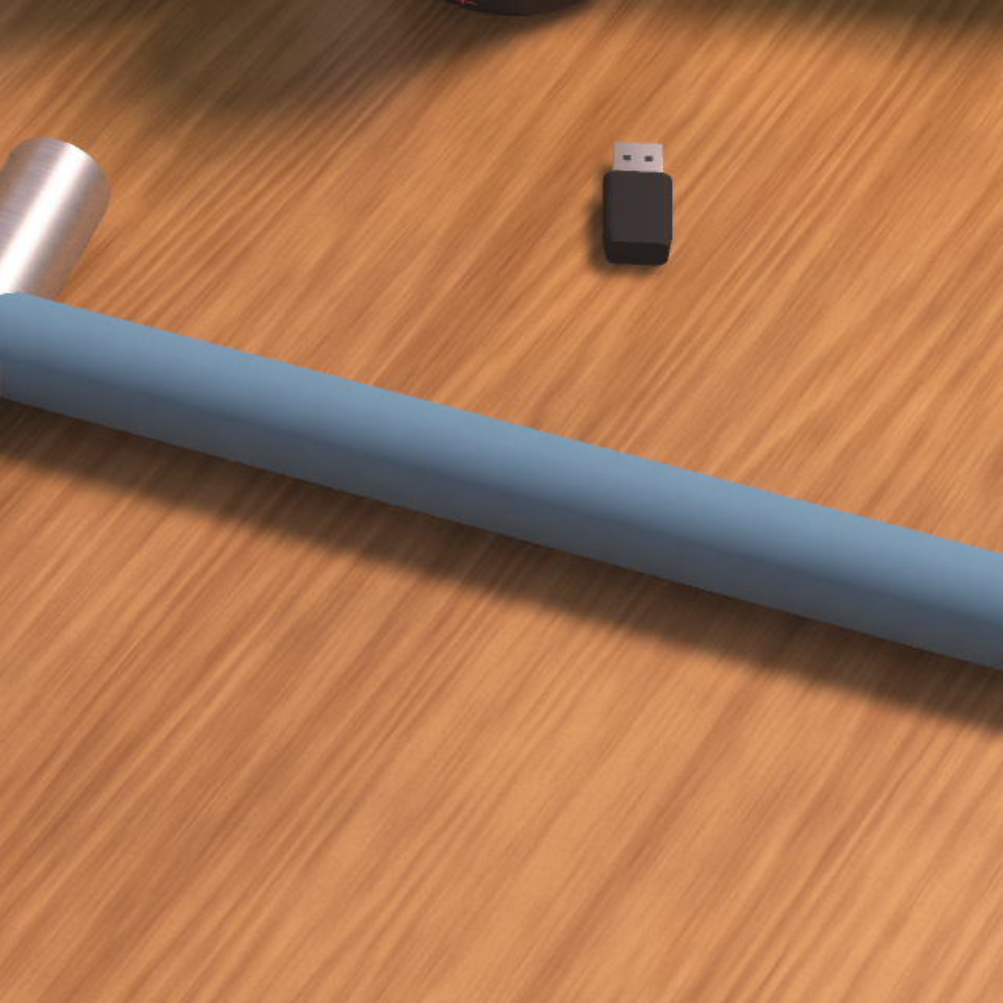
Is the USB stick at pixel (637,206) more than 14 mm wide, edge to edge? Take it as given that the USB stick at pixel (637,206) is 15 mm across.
yep

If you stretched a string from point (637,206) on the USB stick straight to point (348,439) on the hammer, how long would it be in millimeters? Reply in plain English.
Straight line: 104 mm.

